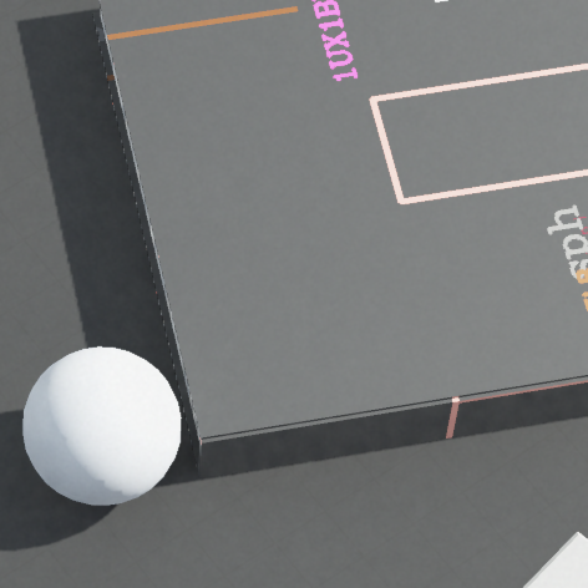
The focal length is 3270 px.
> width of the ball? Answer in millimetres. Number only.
39
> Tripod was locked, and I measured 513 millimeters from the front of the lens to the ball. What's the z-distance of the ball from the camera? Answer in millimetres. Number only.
513
